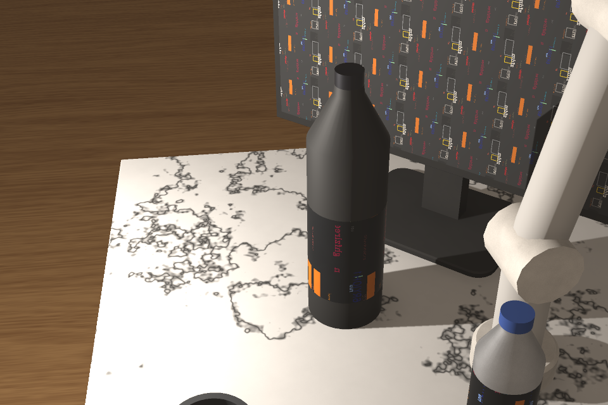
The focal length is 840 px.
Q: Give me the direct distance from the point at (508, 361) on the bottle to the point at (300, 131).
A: 72.7 in
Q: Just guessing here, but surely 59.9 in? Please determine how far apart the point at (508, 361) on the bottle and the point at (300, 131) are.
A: 72.7 in
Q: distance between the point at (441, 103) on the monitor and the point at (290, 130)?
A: 60.3 in
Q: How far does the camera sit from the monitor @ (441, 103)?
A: 41.1 in
